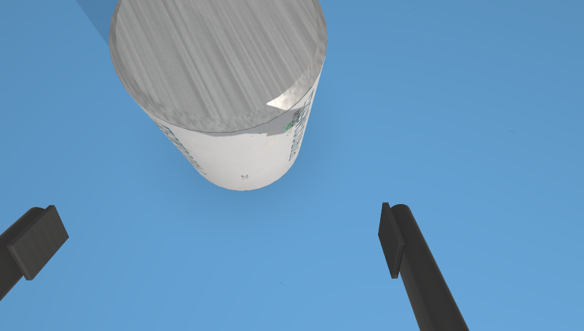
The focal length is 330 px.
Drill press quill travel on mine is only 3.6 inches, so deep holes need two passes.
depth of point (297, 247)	8 inches
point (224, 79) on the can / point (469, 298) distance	8 inches
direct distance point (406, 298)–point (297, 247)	3 inches
